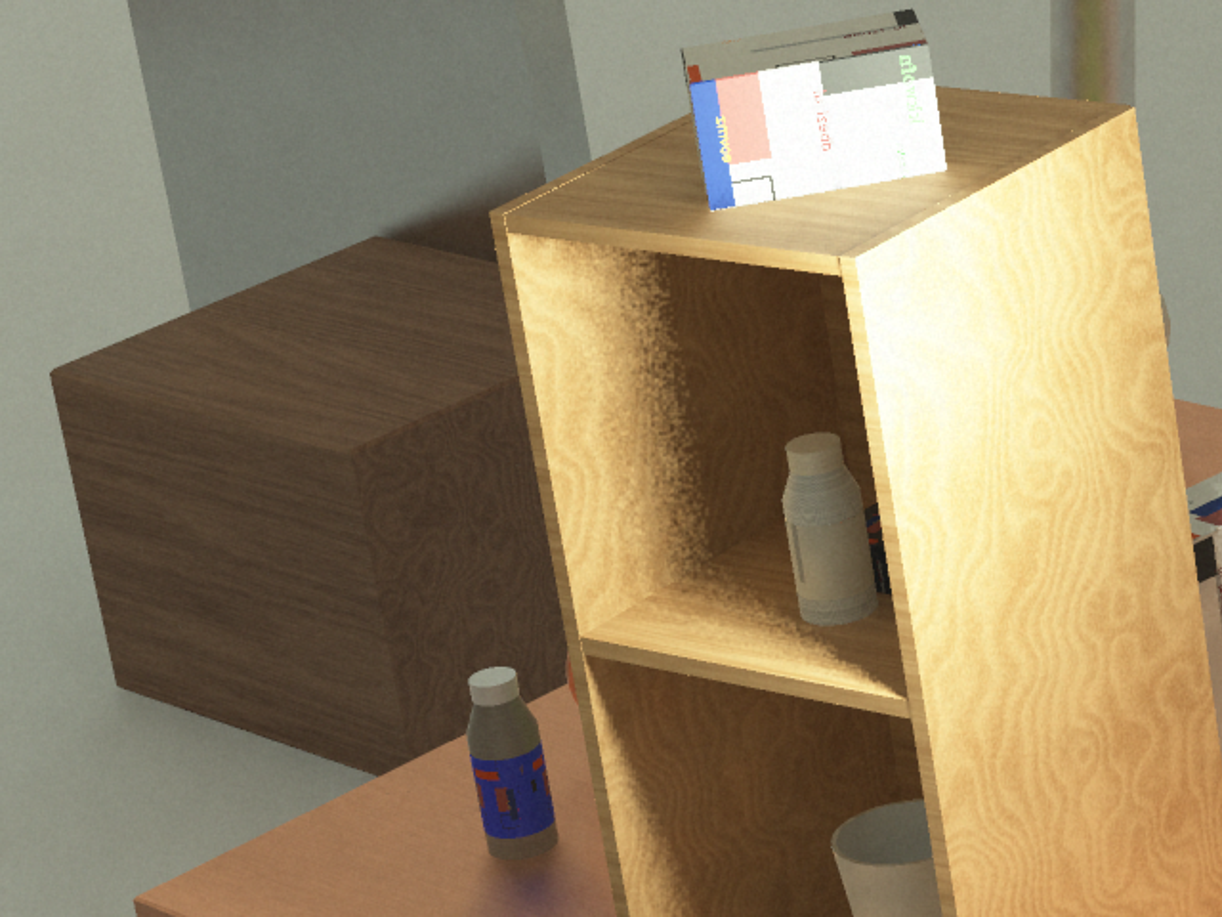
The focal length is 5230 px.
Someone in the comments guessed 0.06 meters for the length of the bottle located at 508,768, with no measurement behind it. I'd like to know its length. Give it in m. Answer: 0.12
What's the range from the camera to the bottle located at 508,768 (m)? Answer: 3.25
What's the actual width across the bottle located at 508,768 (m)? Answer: 0.05
